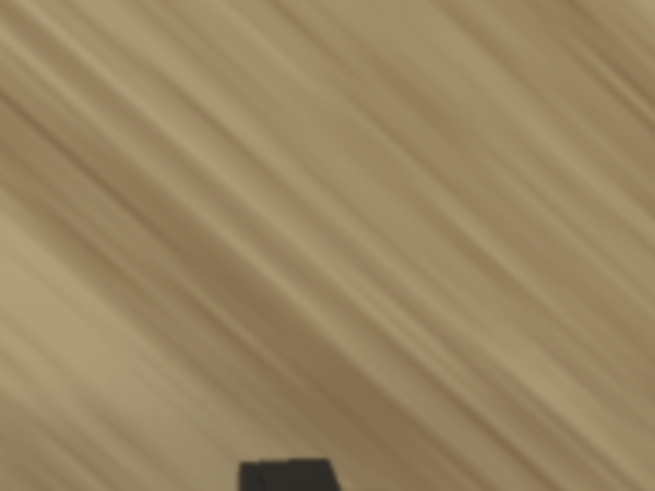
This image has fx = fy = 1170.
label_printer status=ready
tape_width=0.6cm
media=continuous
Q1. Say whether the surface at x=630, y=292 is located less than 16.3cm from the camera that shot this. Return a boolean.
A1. true

